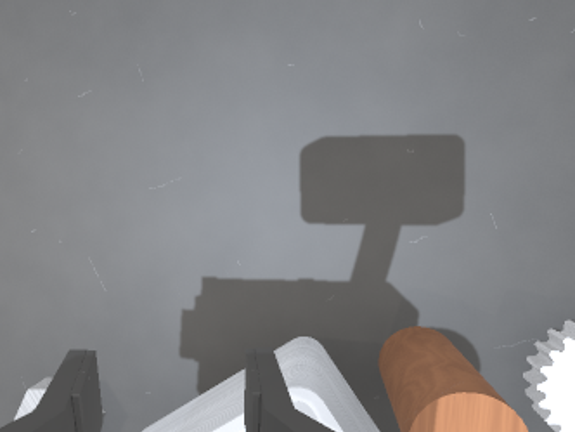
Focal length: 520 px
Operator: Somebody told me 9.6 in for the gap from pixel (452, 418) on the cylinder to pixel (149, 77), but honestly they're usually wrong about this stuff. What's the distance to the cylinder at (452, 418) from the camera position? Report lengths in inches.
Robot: approximately 6.7 in
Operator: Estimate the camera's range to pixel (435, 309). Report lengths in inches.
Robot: approximately 10.1 in
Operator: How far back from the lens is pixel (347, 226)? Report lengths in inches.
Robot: approximately 10.2 in
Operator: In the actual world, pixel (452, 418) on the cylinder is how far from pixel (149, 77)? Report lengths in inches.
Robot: approximately 7.9 in
